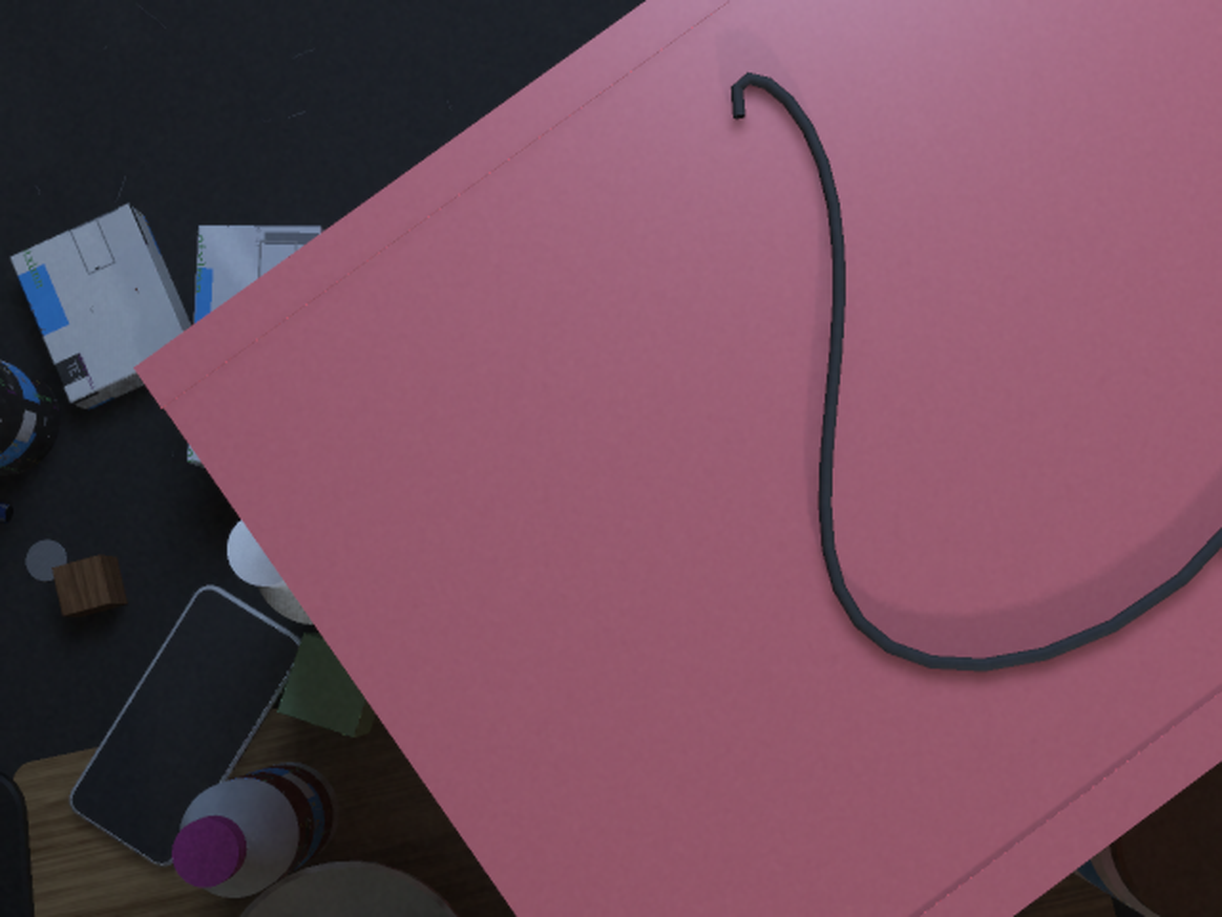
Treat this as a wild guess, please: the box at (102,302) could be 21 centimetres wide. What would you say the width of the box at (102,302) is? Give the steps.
Distance from the camera ≈ 84.7 cm
Edges: (43, 334), (171, 279)
Size in pixels = √((171 - 43)² + (334 - 279)²) = 139 px
Focal length ≈ 1550 px
Physical size = distance from the camera × size in pixels / focal length = 84.7 × 139 / 1550 = 7.6 cm
